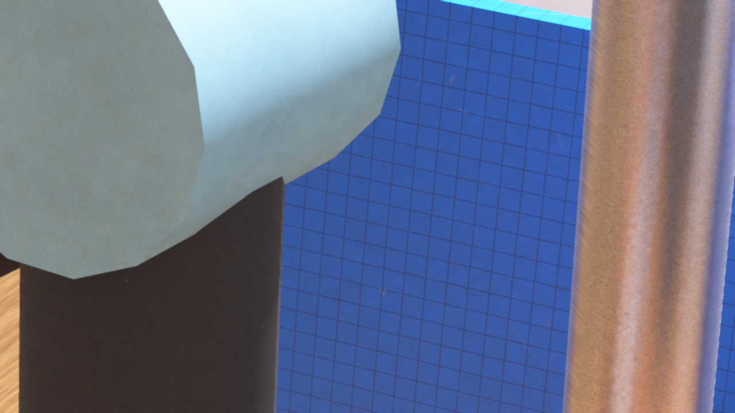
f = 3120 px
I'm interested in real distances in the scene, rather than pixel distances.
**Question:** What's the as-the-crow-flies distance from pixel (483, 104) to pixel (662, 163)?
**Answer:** Around 31.1 centimetres

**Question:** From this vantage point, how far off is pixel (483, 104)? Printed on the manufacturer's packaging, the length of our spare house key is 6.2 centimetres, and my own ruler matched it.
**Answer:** Around 176.1 centimetres

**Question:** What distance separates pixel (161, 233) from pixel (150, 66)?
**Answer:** Around 4.4 centimetres

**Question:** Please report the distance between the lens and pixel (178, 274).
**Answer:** Around 83.1 centimetres

